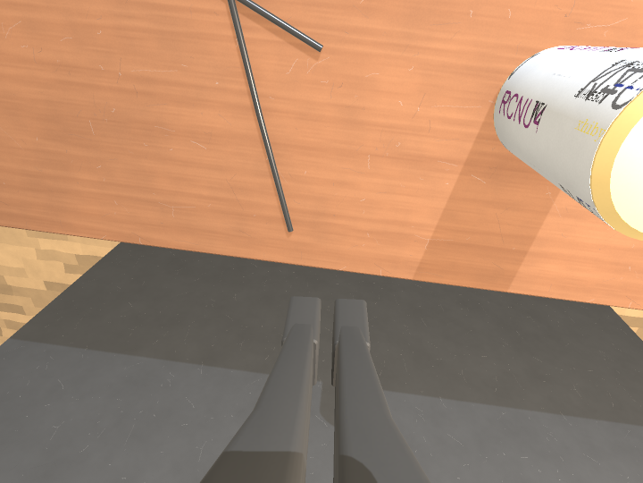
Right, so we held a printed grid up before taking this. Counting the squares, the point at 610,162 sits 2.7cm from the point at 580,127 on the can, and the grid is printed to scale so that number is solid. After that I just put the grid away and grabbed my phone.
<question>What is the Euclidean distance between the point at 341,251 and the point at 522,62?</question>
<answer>approx. 21.8cm</answer>
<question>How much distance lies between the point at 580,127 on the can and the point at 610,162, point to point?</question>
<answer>2.7cm</answer>
